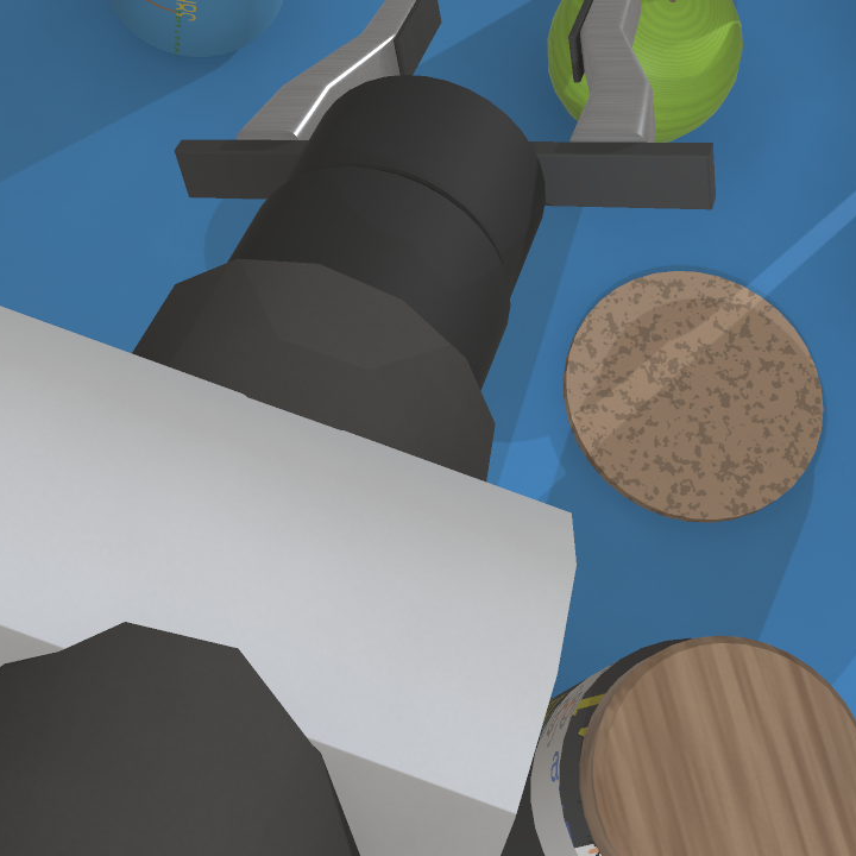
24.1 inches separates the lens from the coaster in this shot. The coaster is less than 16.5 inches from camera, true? No
